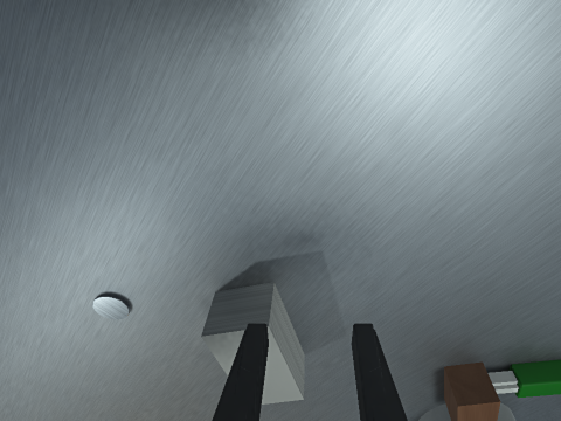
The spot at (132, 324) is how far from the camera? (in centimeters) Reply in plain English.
19.4cm or so.
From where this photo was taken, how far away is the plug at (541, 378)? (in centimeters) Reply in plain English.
18.1cm or so.
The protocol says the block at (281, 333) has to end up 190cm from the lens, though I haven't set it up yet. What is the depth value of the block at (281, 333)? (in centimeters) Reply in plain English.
It's roughly 16.1cm from the lens.
